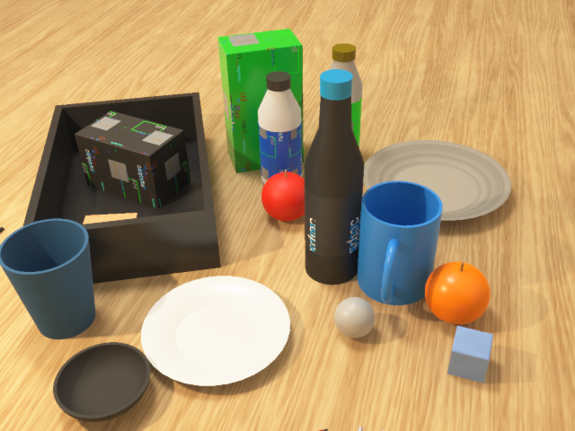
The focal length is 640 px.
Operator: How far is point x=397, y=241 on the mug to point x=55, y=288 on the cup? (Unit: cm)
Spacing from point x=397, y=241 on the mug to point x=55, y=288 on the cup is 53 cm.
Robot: 53 cm
